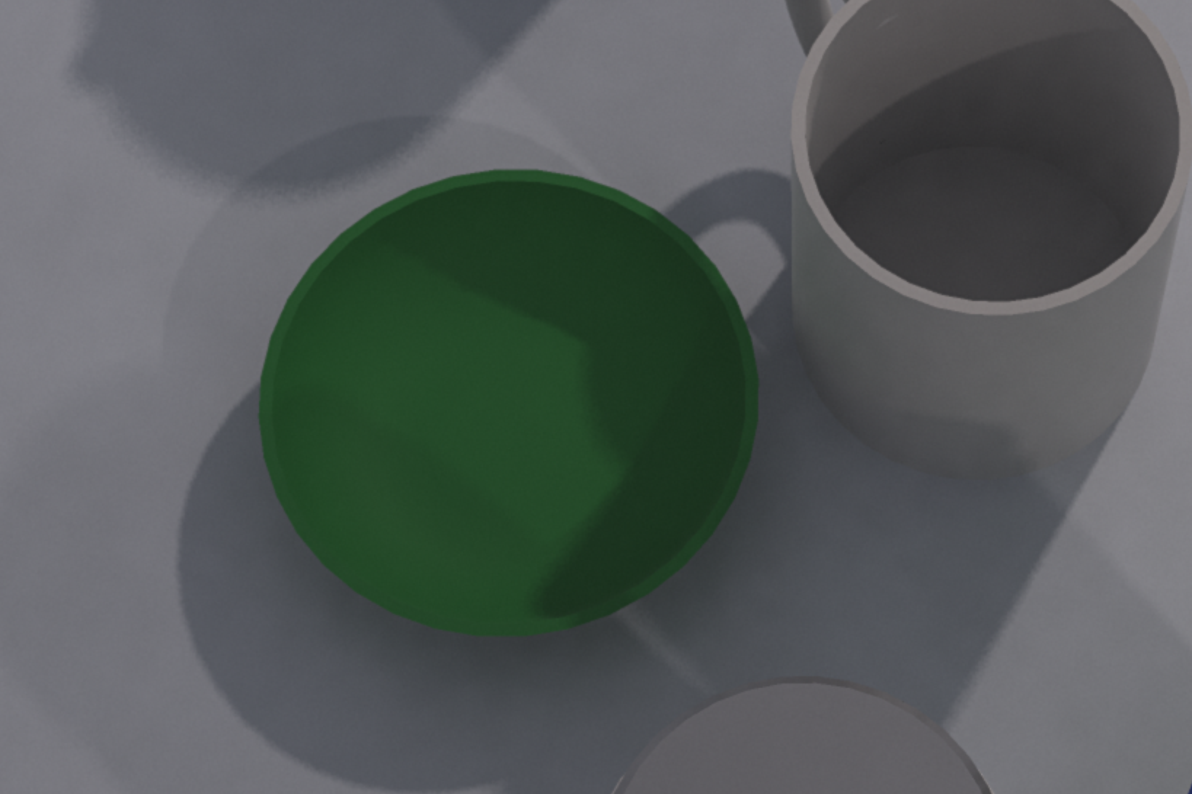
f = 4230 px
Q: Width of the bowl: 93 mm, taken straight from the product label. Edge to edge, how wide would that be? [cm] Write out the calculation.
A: True size ≈ 9.3 cm (from the question)
There's nothing to calculate: the width is 9.3 cm.
